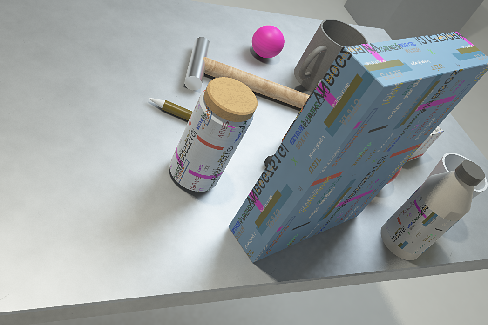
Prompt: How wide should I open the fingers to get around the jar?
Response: 0.063 metres.

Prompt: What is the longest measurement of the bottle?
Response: 0.16 metres.

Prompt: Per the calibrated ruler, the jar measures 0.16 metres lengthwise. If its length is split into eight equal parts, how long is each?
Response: 0.02 metres.

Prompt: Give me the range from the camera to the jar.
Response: 0.645 metres.

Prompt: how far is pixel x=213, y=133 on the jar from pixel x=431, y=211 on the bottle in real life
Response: 0.314 metres.

